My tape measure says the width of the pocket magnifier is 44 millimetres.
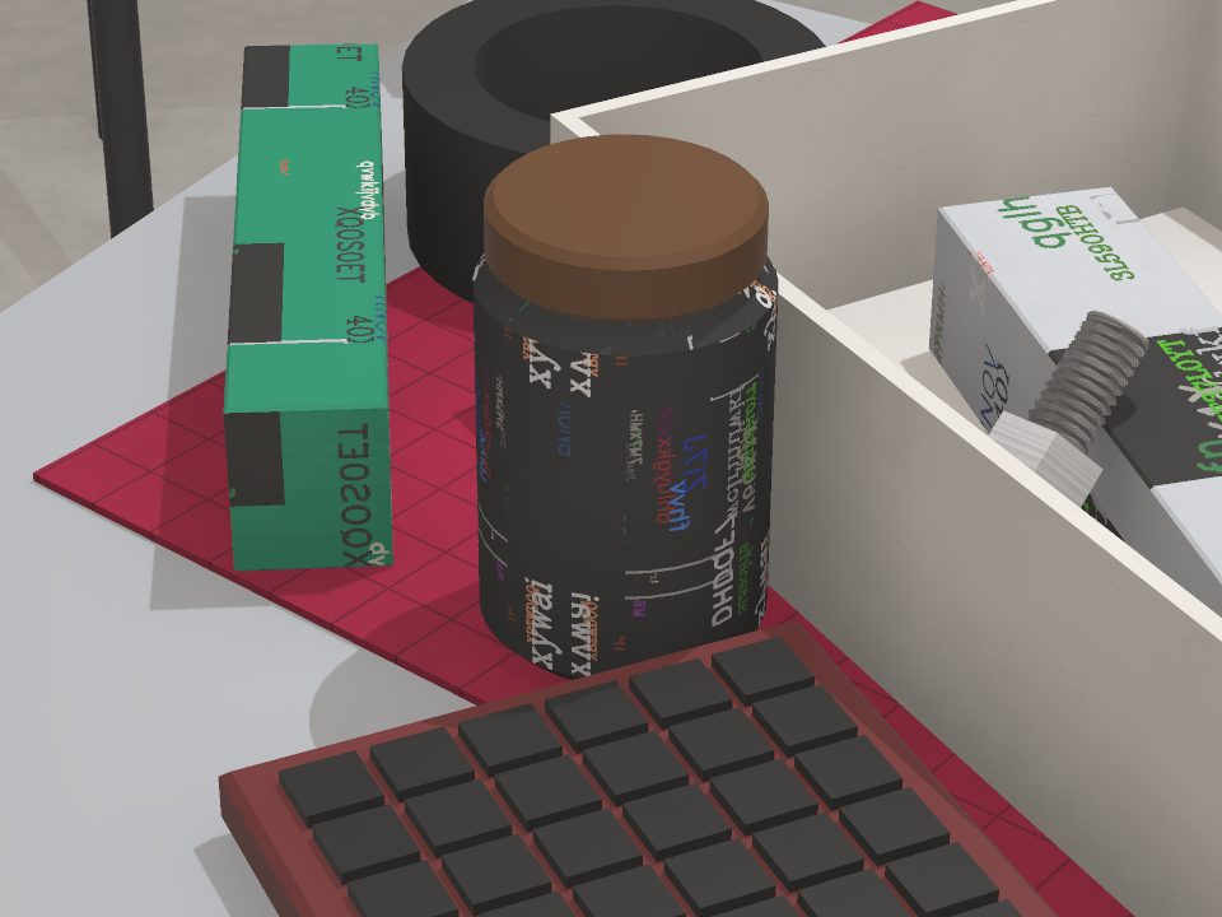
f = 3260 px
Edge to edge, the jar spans 61 millimetres.
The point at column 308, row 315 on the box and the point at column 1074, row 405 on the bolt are 177 millimetres apart.
